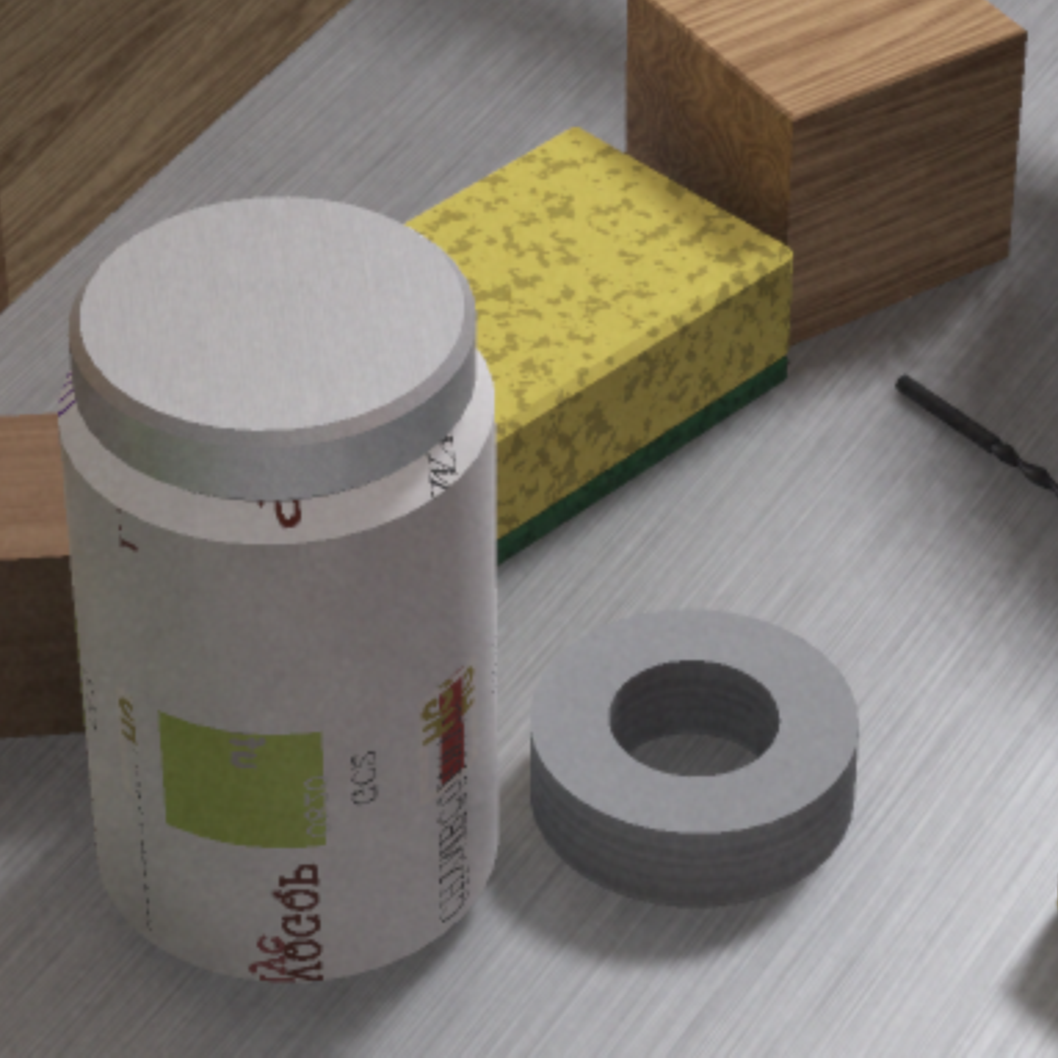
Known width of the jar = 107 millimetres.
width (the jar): 107 millimetres
